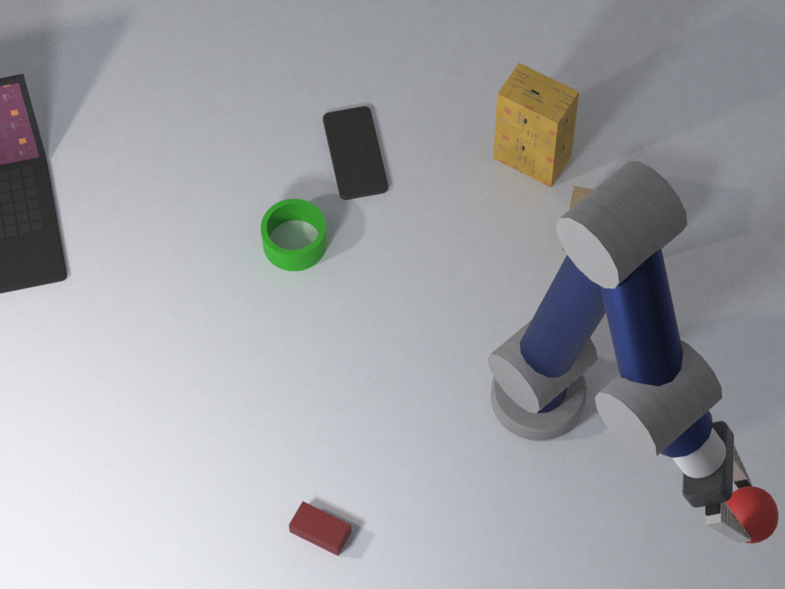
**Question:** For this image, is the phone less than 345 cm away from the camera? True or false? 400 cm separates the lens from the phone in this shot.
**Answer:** False.

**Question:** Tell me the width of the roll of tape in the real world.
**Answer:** Approx. 12 cm.

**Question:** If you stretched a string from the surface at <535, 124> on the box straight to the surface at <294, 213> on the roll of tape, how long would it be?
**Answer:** Approx. 47 cm.

